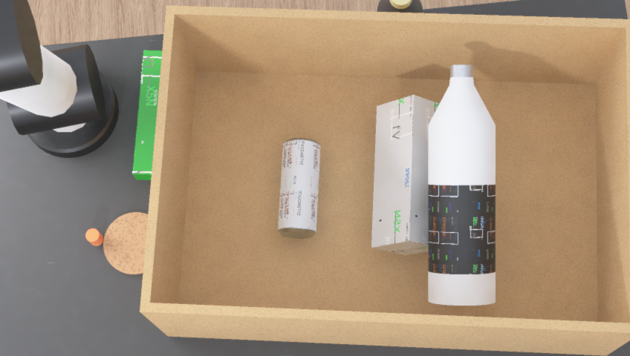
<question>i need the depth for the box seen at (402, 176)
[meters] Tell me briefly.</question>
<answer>Seen from the camera, the box seen at (402, 176) lies at a depth of 1.67 m.</answer>
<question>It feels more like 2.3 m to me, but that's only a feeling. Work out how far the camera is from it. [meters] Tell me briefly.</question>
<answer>The box seen at (402, 176) is at a depth of 1.67 m.</answer>
